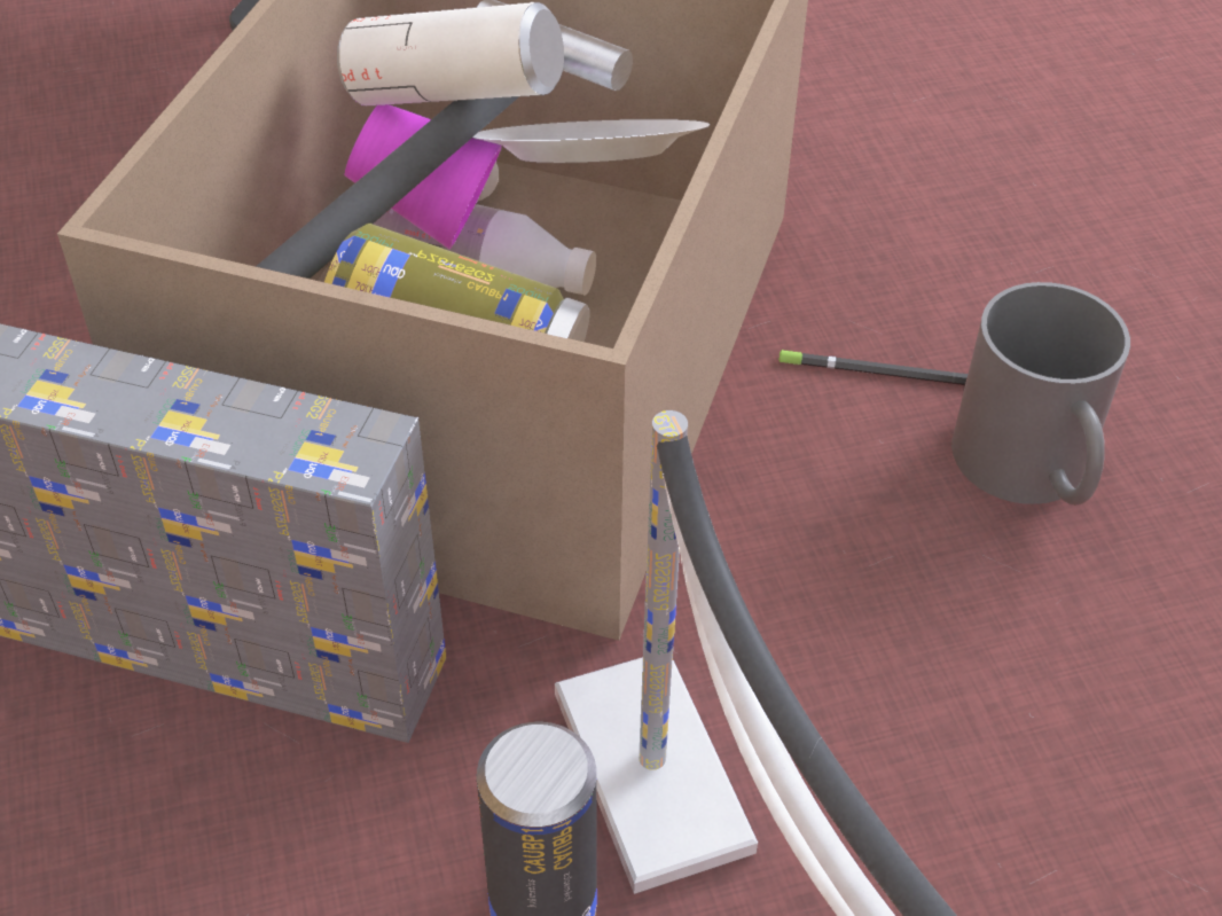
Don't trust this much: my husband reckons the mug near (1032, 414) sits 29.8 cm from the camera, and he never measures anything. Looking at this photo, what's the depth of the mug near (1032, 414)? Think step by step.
Real size ≈ 13.5 cm
Opposite edges: (1016, 501), (1064, 285)
Apparent size = √((1064 − 1016)² + (501 − 285)²) = 221 px
Focal length ≈ 1590 px
Distance from the camera = focal length × real size / apparent size = 1590 × 13.5 / 221 = 97.1 cm
